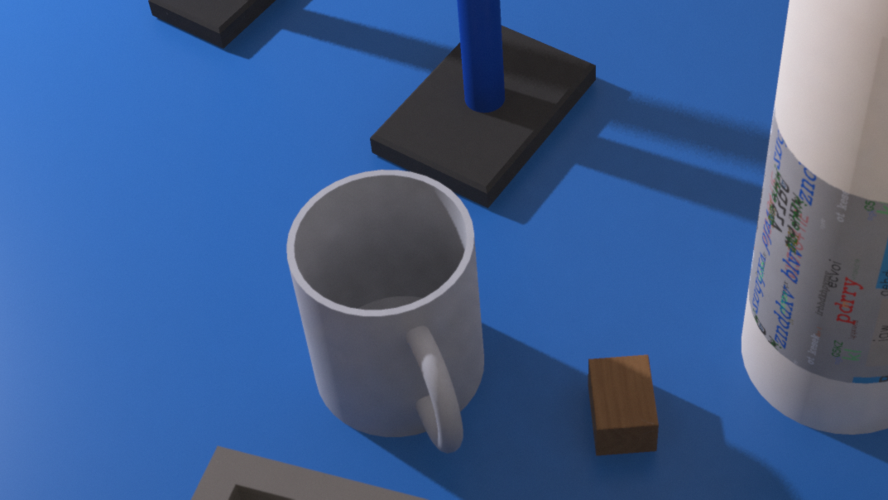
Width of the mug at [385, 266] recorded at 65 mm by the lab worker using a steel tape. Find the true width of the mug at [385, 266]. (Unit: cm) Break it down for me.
True size = 6.5 cm (as stated)
So the width is 6.5 cm.
